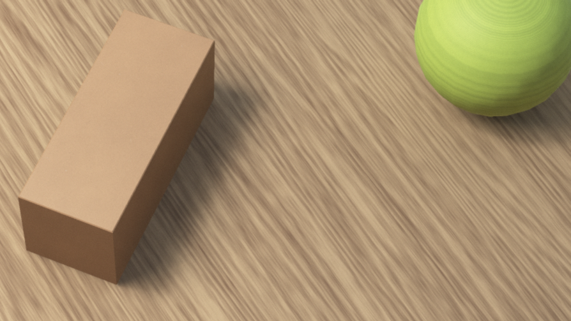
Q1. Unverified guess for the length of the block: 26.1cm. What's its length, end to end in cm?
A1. That's around 11.7cm.

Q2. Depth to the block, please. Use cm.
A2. About 78.8cm from the camera.

